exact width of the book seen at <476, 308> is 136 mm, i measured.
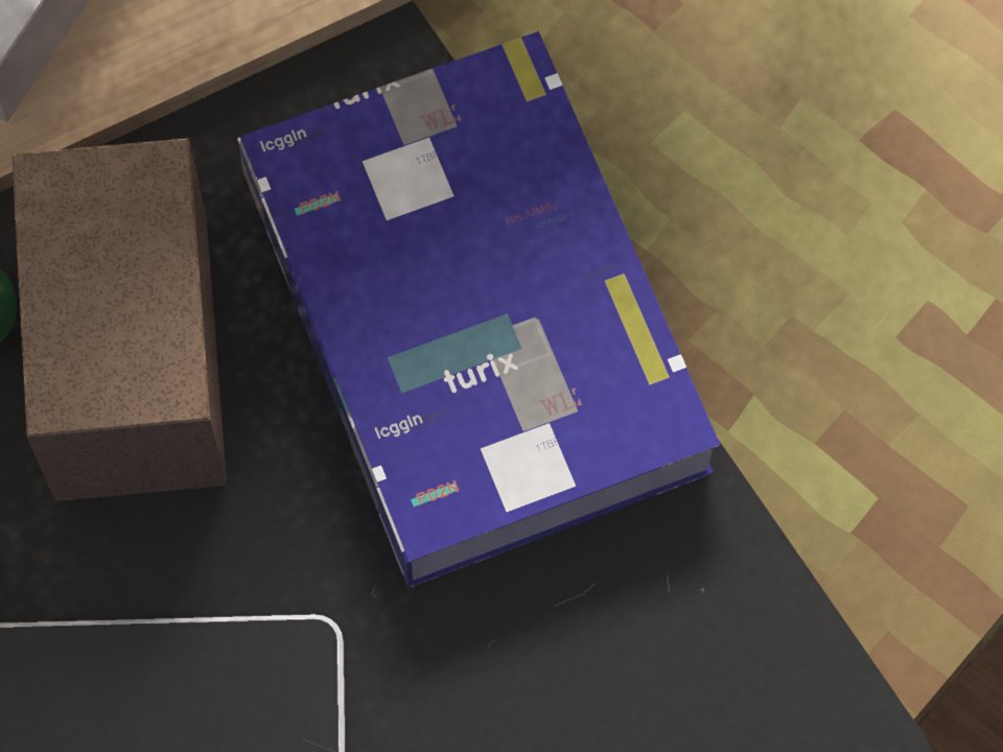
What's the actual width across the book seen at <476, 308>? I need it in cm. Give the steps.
Real span ≈ 13.6 cm, as given
No estimate is needed, so the answer is 13.6 cm.
